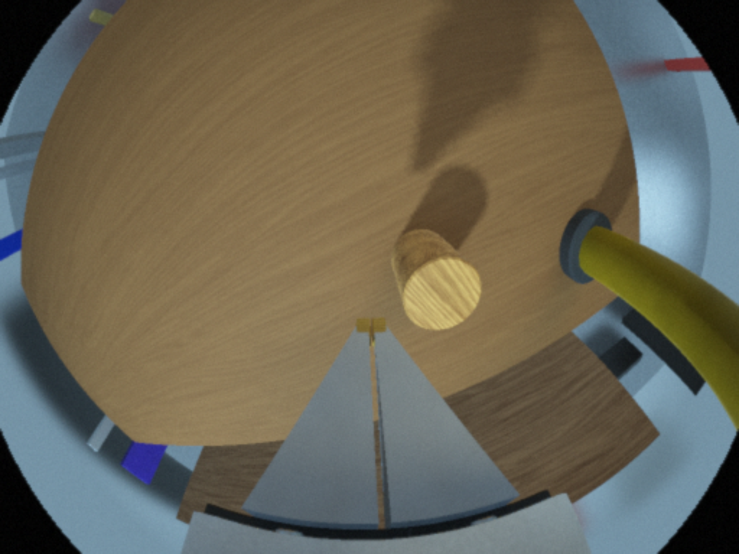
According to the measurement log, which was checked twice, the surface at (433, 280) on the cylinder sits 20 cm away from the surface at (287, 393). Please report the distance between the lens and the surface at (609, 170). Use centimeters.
13.9 centimeters
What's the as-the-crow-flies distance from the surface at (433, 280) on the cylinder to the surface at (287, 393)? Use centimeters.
20 centimeters
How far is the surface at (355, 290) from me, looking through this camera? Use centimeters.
18.1 centimeters
